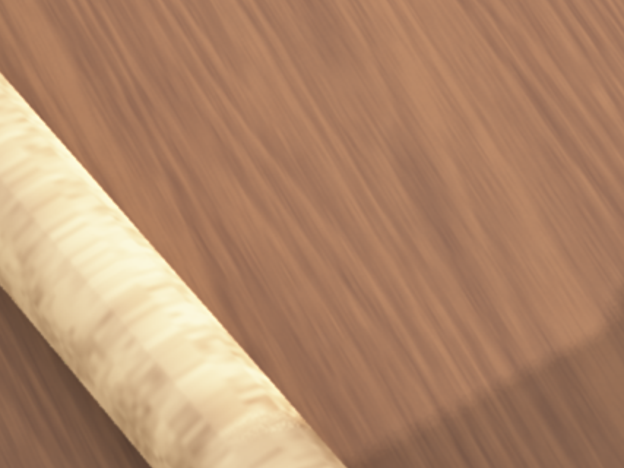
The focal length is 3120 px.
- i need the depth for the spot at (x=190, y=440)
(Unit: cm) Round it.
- 51 cm
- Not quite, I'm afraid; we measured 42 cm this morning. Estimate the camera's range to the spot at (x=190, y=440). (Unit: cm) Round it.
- 42 cm
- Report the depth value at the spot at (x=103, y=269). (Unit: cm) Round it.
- 44 cm
